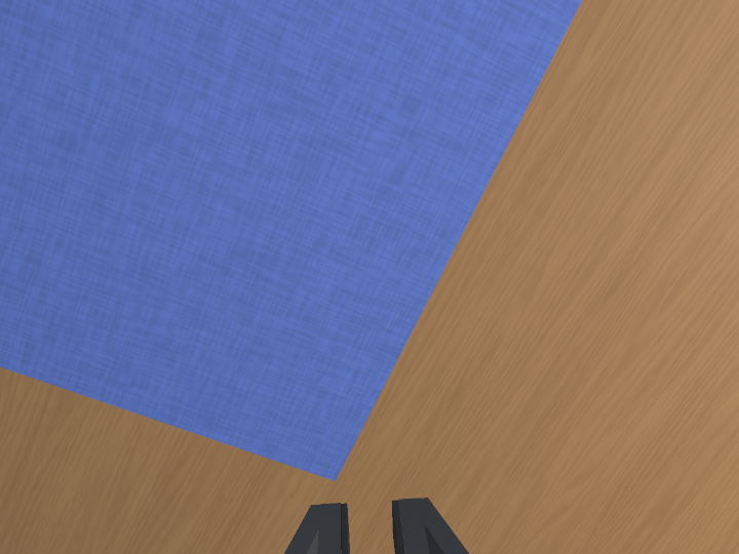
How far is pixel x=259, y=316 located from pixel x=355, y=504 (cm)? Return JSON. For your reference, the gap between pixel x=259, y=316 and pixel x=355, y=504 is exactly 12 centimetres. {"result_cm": 12}
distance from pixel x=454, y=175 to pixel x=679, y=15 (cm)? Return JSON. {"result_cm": 11.7}
